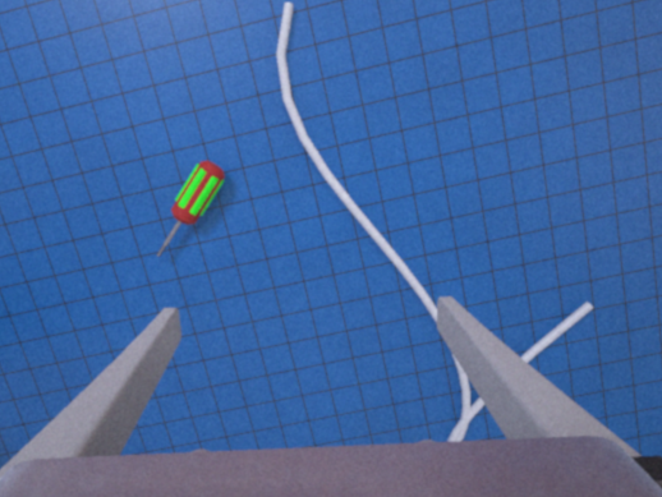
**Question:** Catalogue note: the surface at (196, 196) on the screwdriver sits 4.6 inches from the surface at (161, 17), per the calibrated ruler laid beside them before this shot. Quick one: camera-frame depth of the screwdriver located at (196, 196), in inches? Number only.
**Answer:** 11.2

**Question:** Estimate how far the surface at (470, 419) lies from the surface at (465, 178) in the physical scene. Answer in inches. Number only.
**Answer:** 7.1

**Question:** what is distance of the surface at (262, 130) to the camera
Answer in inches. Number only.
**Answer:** 11.6

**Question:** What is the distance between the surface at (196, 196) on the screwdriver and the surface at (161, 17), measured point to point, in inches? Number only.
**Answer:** 4.6

